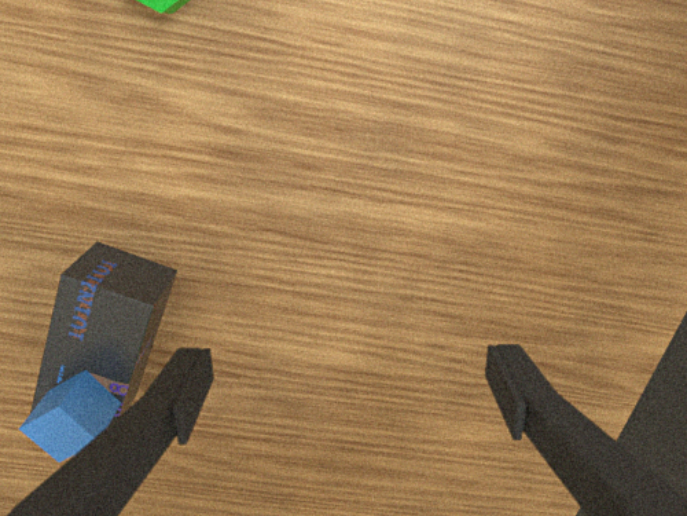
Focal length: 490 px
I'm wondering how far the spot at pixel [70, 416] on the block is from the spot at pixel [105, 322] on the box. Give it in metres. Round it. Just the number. 0.05
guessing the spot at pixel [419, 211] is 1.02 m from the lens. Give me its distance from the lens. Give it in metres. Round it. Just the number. 0.28
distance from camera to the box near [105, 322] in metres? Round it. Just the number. 0.26
